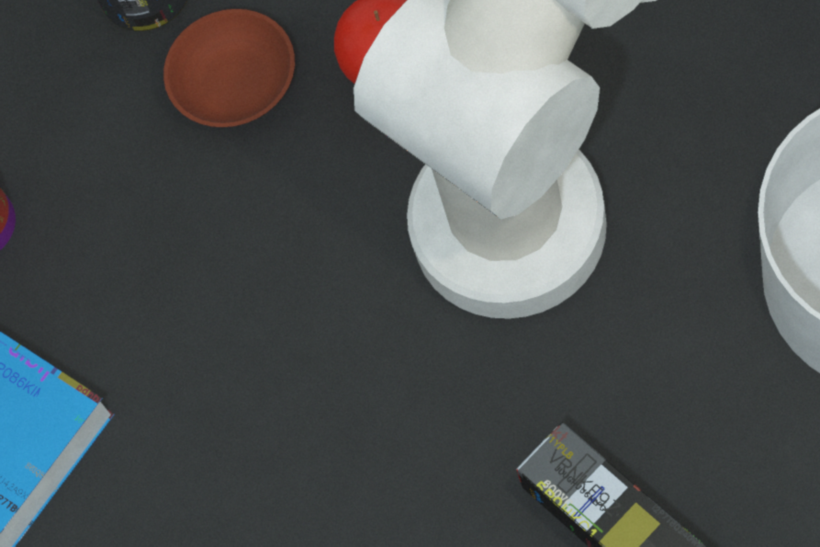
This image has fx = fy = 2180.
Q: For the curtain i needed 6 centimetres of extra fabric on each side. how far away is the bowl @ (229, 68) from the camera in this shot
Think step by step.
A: Physical size ≈ 8.9 cm
Opposite edges: (164, 68), (293, 68)
Size in the image = 293 - 164 = 129 px
Distance = focal length × physical size / size in the image = 2180 × 8.9 / 129 = 150.4 cm
